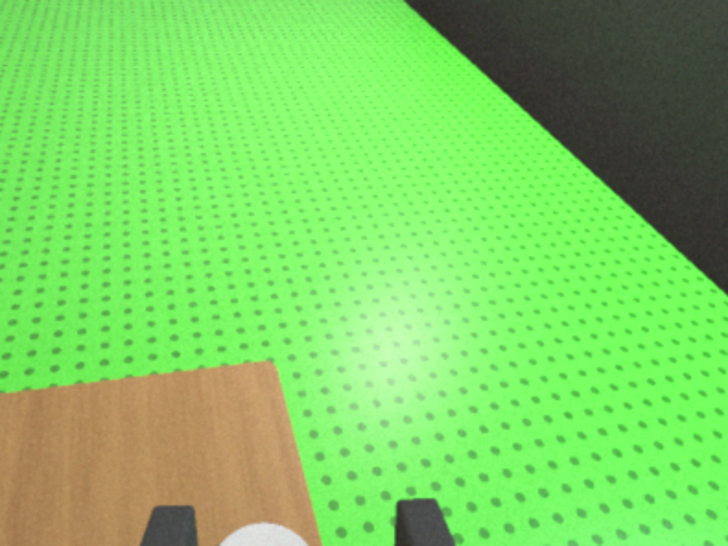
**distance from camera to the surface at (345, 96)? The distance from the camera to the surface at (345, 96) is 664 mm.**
664 mm.

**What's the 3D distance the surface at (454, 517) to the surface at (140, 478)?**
168 mm.

